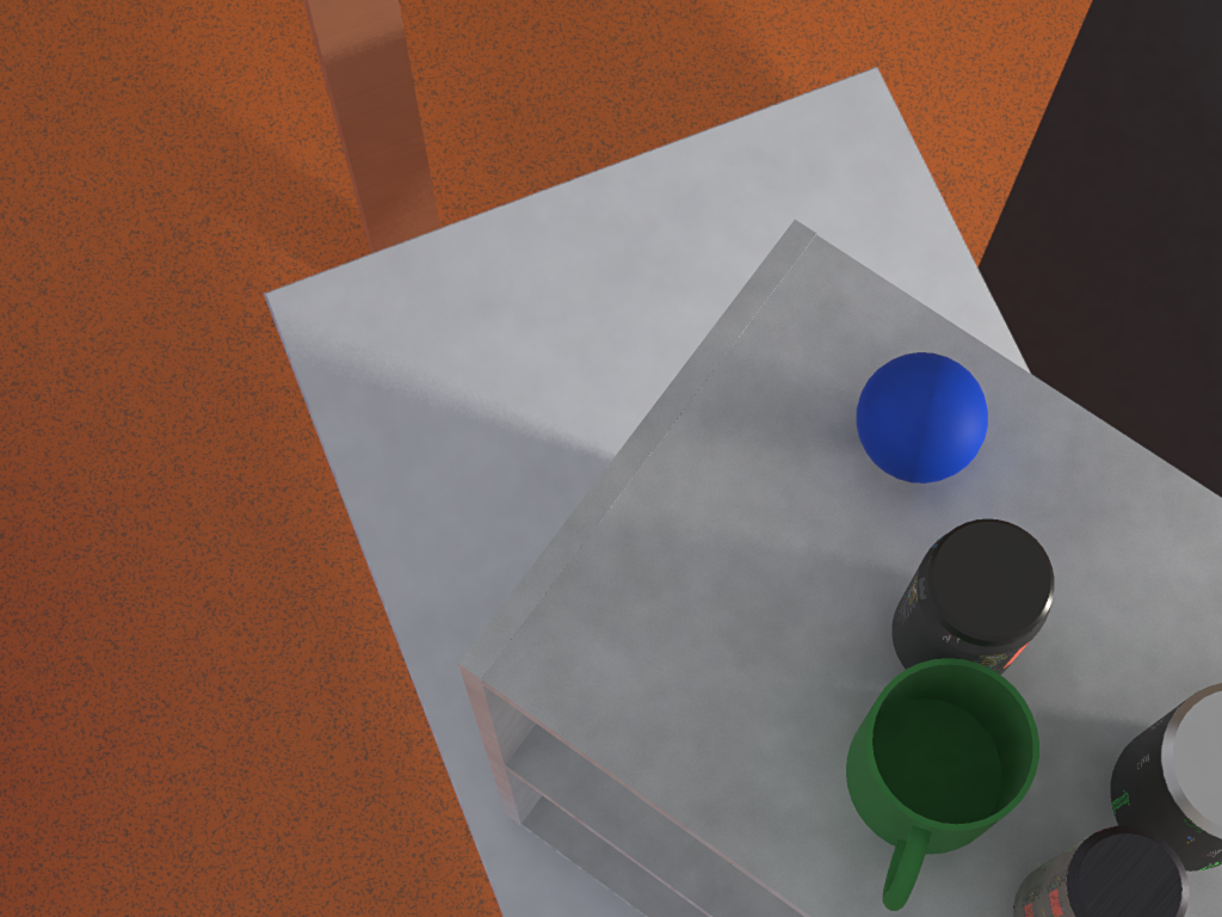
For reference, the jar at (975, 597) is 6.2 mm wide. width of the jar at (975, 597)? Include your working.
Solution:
6.2 mm can't be right, so I'll go by the picture.
Depth ~ 96.9 cm
Opposite edges: (915, 572), (1033, 637)
Span in the image = sqrt((1033 - 915)**2 + (637 - 572)**2) = 135 px
Focal length ~ 2080 px
Real span = depth * span in the image / focal length = 96.9 * 135 / 2080 = 6.3 cm
